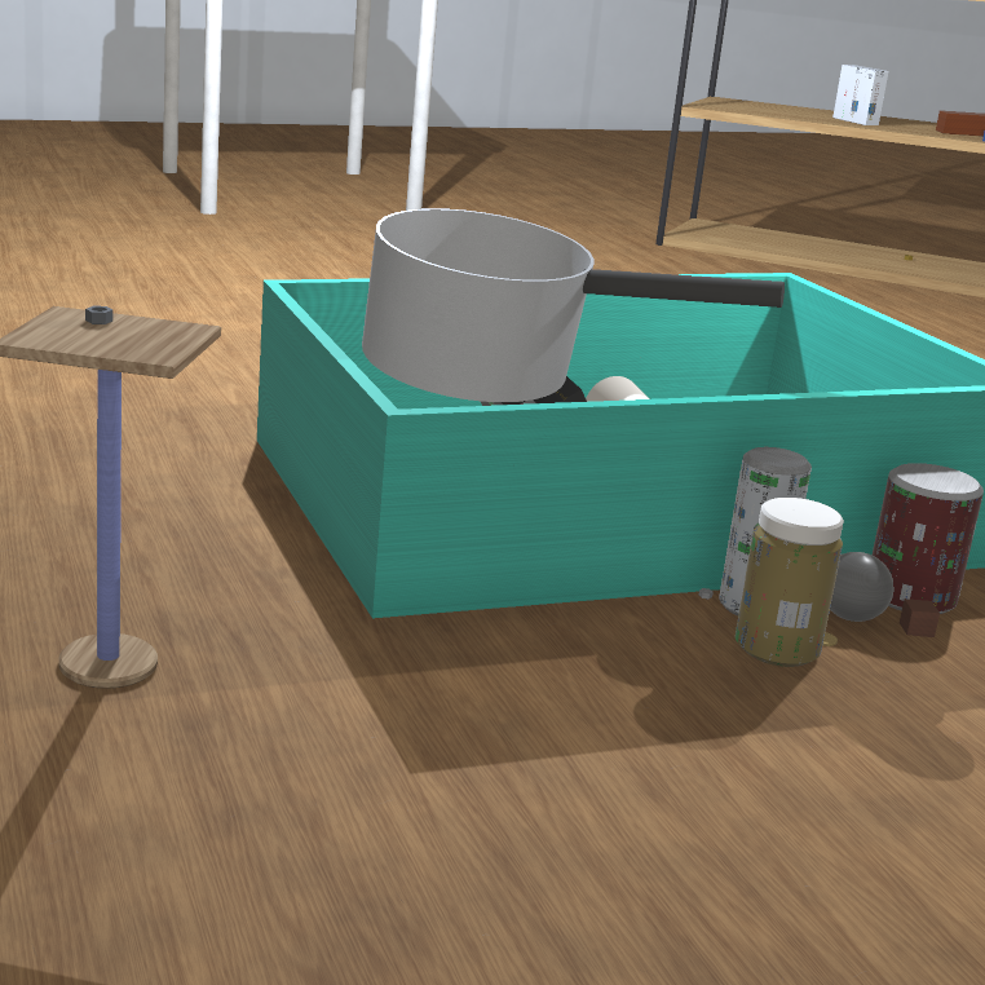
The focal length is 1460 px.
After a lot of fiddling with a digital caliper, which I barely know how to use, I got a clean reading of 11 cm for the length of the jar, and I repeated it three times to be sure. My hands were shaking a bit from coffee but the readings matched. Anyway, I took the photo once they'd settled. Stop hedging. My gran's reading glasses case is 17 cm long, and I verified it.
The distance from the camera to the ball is 100 cm.
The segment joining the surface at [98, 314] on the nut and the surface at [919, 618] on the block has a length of 60 cm.
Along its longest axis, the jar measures 11 cm.
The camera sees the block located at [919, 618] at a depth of 101 cm.
